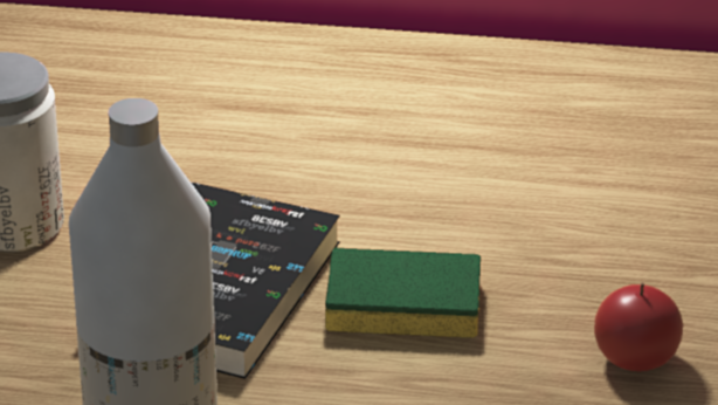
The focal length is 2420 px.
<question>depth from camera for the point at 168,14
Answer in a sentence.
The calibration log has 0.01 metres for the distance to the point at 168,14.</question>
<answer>About 2.2 metres, going by the photo. Is 0.01 metres a typo?</answer>
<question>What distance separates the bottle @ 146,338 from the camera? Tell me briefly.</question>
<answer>1.49 metres.</answer>
